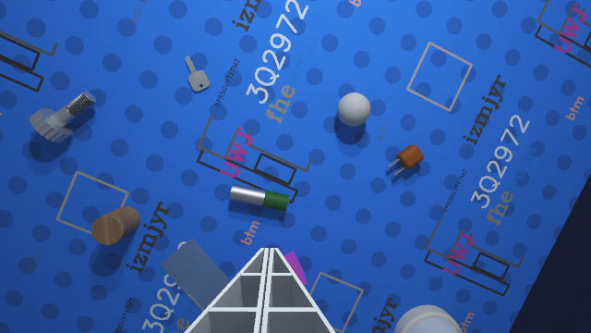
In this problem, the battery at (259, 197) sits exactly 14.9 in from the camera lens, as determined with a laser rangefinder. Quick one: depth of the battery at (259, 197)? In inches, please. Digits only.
14.9

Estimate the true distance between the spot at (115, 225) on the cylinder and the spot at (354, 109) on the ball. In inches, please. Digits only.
11.6

